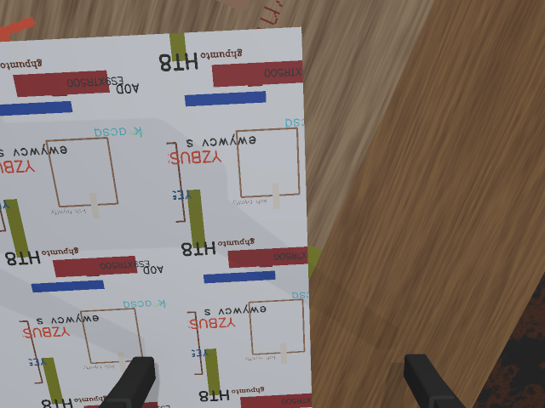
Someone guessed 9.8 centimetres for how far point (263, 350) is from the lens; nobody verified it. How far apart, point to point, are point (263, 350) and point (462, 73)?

13.4 centimetres.

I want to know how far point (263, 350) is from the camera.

15 centimetres.

